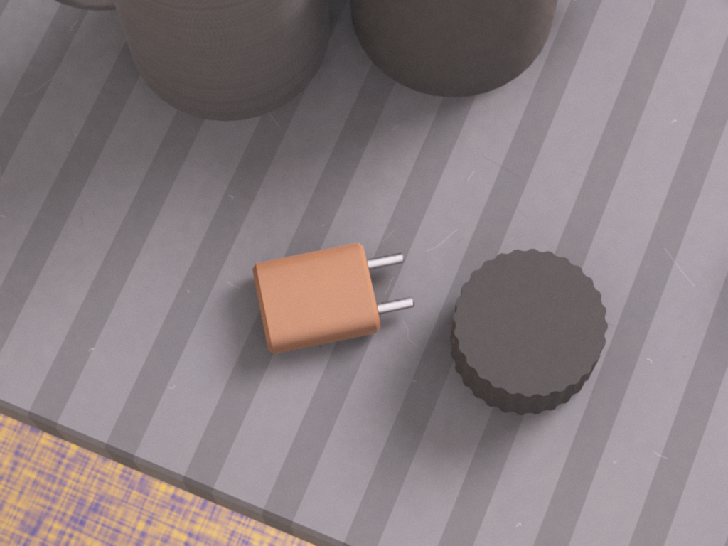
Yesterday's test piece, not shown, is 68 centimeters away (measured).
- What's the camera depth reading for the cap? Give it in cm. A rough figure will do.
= 59
